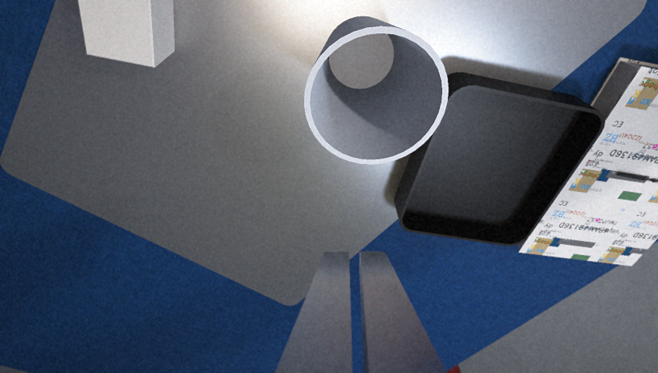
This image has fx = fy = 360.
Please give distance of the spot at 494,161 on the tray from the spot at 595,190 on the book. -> 8.5 centimeters
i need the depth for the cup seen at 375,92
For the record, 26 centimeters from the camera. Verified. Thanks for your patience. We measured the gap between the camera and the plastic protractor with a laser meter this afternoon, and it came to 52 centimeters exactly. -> 26 centimeters
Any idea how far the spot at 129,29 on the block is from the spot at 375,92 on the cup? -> 15.8 centimeters
